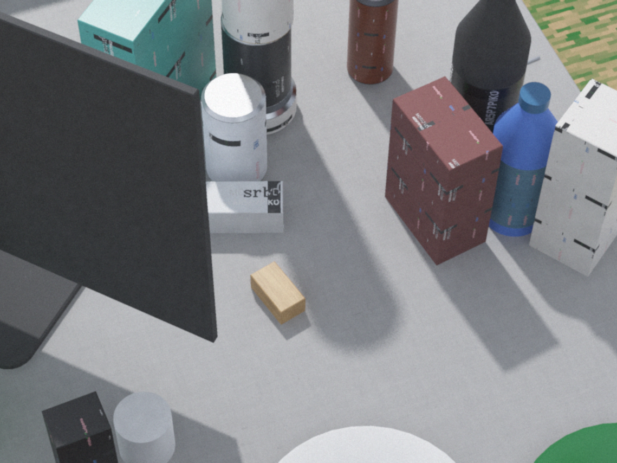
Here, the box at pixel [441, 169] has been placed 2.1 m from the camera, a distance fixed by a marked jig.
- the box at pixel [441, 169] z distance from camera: 2.1 m
